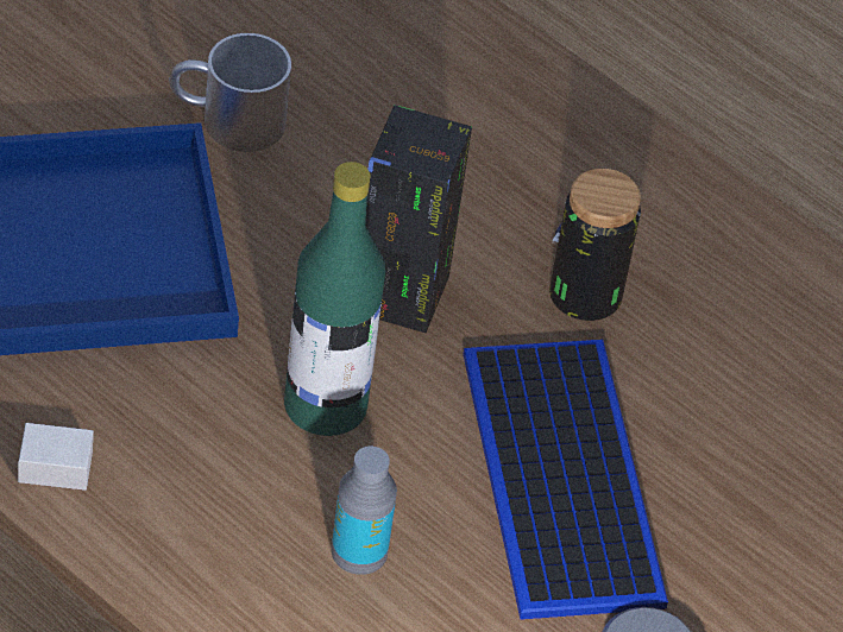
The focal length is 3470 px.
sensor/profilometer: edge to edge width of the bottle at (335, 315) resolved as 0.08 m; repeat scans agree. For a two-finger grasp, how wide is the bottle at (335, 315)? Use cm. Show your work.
Actual size = 8.0 cm (given)
No estimate is needed, so the answer is 8.0 cm.
